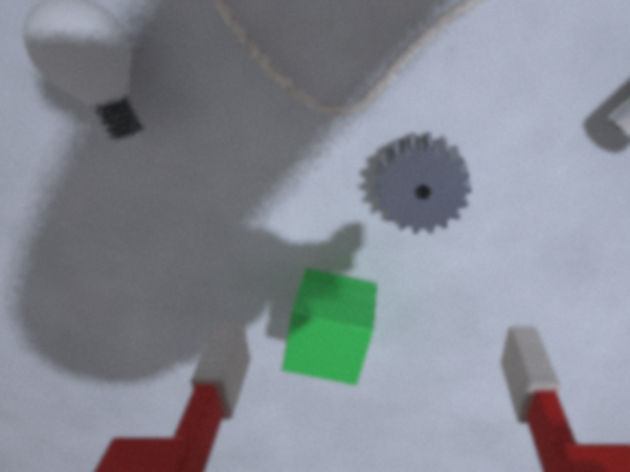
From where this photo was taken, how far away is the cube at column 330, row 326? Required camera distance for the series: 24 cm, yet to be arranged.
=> Approx. 23.2 cm
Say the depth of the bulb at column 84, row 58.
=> Approx. 19.4 cm
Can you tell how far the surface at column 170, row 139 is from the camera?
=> Approx. 24.3 cm
